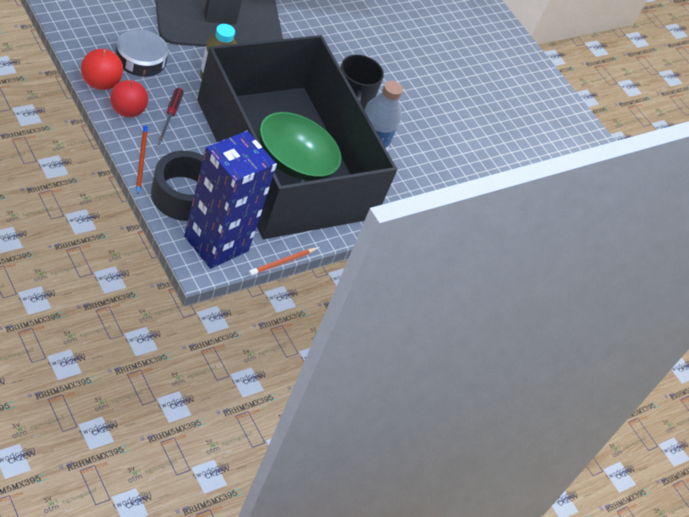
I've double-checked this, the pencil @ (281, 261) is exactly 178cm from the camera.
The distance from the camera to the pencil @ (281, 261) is 178cm.
